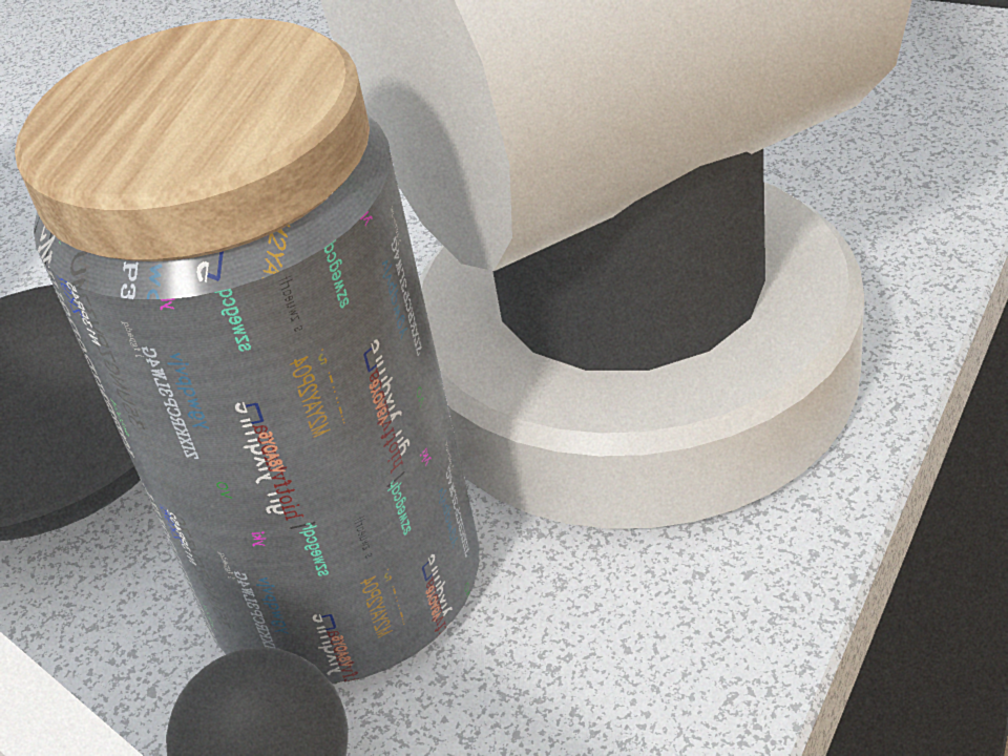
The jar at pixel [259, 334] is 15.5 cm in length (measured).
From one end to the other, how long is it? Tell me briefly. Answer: Using the given value, 15.5 cm.
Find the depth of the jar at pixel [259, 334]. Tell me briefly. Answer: The depth is 26.3 cm.
